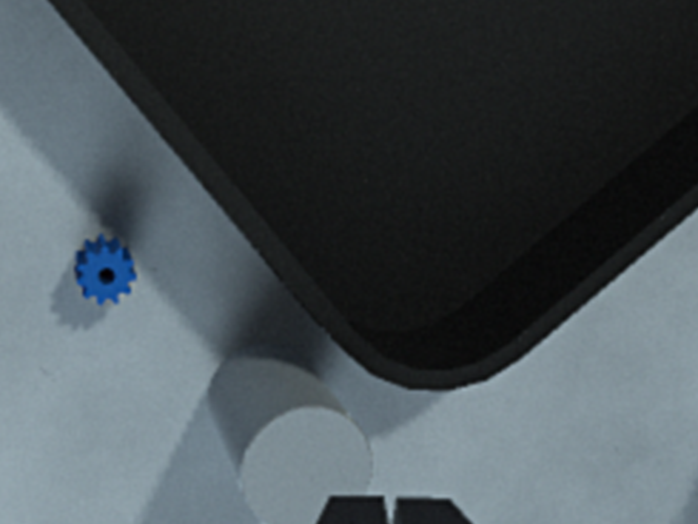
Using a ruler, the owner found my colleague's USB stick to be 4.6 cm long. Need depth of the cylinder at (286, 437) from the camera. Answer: About 31.7 cm
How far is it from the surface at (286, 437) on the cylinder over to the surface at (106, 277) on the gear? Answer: About 8.1 cm
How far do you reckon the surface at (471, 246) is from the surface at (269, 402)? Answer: About 10.4 cm
